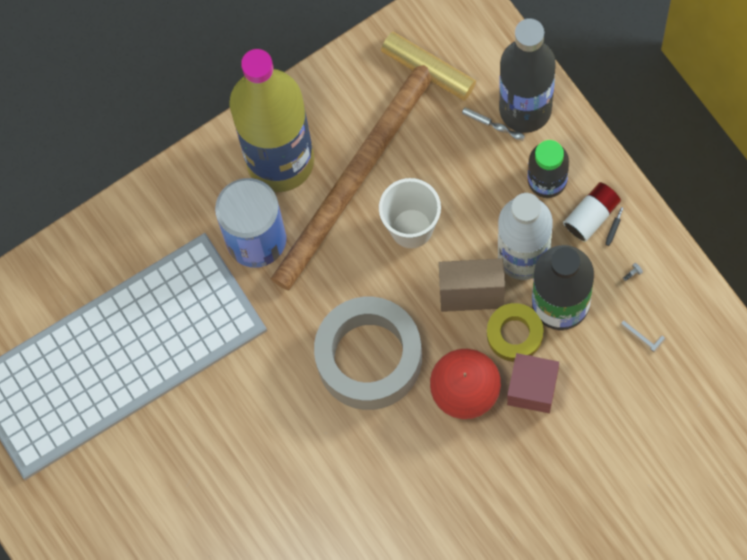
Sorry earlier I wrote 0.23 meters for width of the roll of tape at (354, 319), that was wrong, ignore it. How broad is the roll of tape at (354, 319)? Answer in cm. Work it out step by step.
Distance from the camera: about 261.7 cm
Opposite edges: (314, 353), (421, 353)
Size in the image = 421 - 314 = 107 px
Focal length: about 2450 px
Actual size = distance from the camera * size in the image / focal length = 261.7 * 107 / 2450 = 11.4 cm
